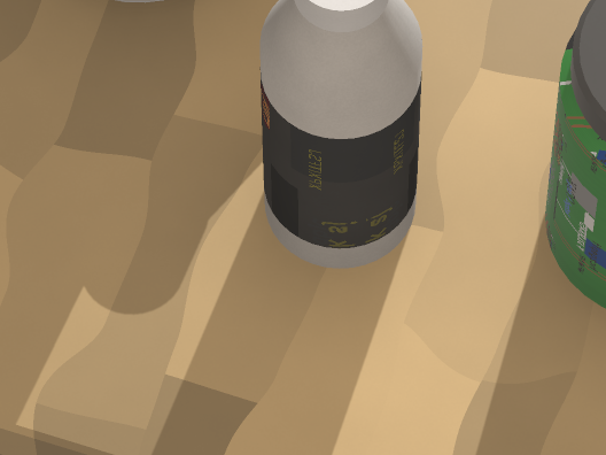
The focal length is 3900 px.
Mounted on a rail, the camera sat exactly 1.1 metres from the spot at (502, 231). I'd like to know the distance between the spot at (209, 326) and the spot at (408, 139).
0.08 metres.
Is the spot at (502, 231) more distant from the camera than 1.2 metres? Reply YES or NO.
NO.
